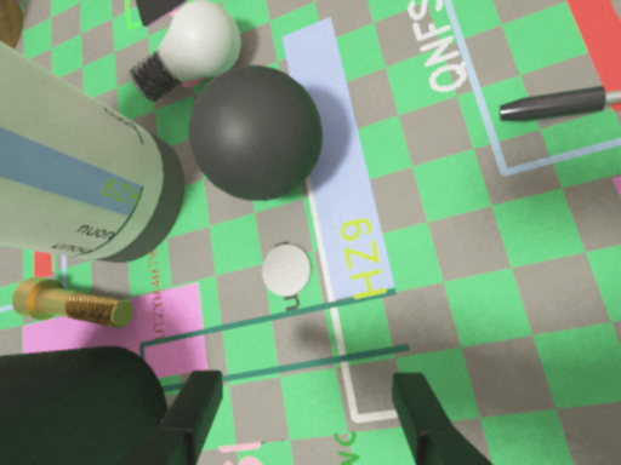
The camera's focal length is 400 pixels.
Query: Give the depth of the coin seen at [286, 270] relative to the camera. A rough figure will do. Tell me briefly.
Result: 15 cm from the camera.
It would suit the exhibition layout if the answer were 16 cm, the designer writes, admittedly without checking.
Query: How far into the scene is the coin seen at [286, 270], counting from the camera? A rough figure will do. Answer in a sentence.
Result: The depth is 15 cm.
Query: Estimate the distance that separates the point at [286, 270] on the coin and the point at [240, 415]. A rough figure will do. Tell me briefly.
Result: 6 cm
